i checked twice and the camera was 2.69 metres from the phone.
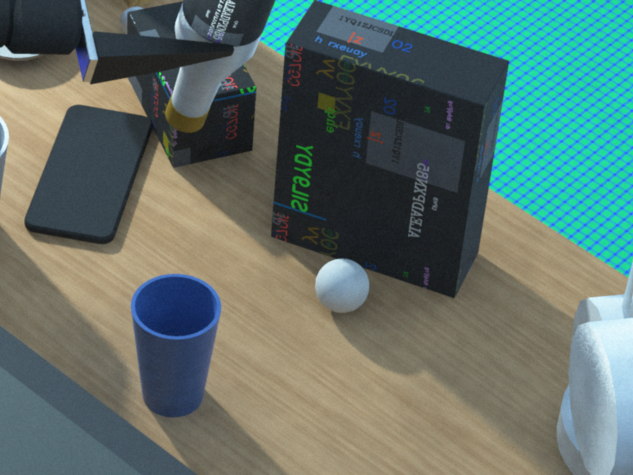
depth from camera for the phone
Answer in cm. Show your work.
Depth = 269.0 cm (as stated)
Answer: 269.0 cm
